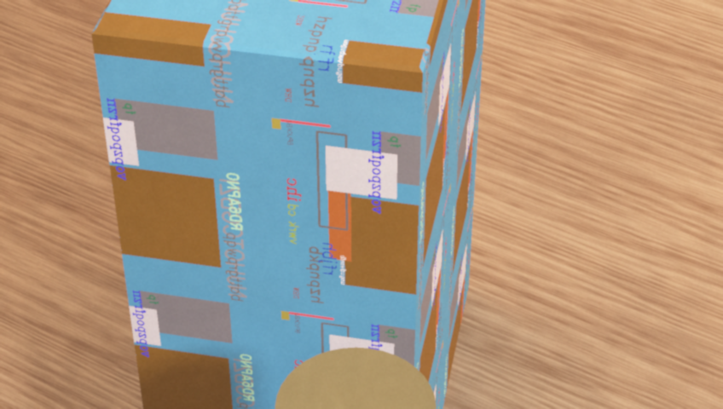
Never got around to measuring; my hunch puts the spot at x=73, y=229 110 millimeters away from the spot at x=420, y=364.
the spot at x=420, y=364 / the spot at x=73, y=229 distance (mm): 176
